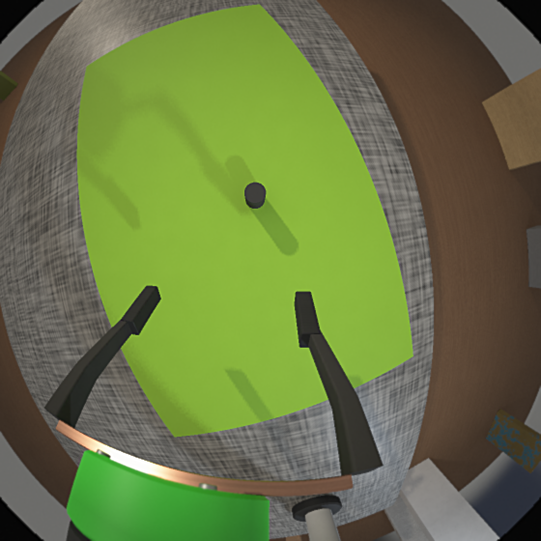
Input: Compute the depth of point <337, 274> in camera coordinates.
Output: About 199 mm from the camera.
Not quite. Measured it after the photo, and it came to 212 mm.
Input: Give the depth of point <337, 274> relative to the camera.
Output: I'll go with the given 212 mm.
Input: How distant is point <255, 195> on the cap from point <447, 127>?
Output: It comes to 1637 mm.
